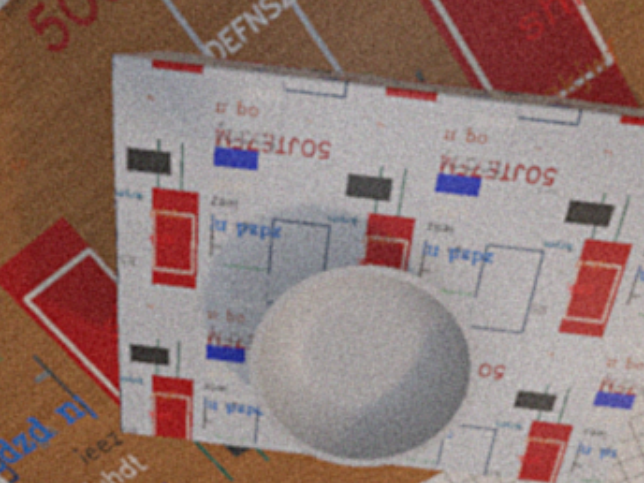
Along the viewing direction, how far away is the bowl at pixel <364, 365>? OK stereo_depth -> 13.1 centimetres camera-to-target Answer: 13.1 centimetres.
